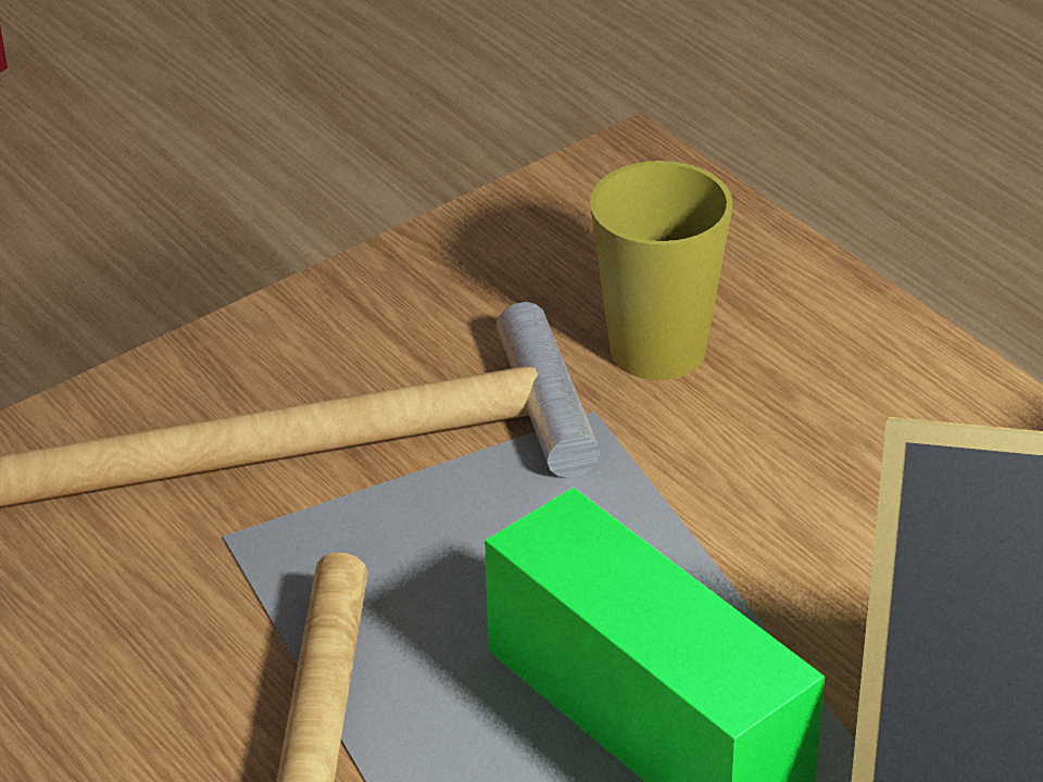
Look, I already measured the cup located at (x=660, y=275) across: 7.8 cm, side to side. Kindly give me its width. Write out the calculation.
True size = 7.8 cm (as stated)
So the width is 7.8 cm.
